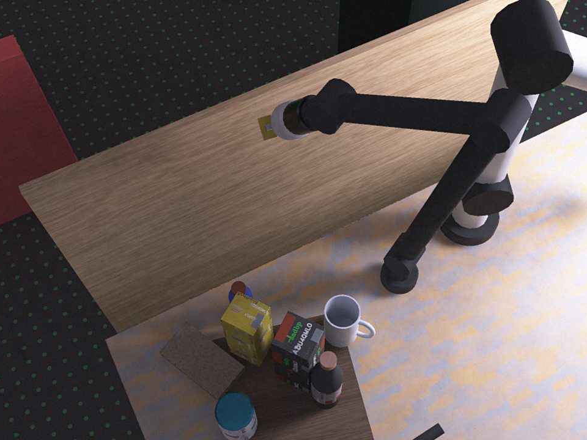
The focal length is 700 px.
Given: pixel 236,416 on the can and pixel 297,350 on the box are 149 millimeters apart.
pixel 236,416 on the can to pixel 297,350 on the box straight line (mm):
149
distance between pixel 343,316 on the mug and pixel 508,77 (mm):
530
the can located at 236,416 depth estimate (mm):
1075
